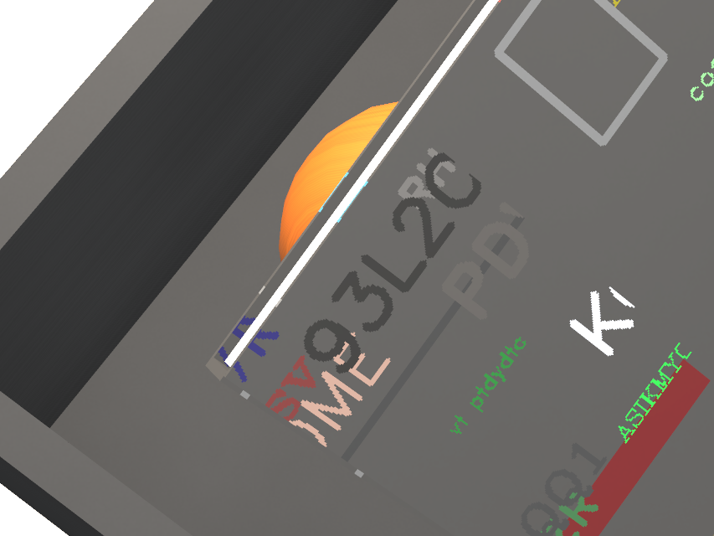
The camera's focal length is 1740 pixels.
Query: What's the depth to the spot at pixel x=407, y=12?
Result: 532 millimeters.
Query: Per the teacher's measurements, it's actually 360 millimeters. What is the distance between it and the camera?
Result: 360 millimeters.
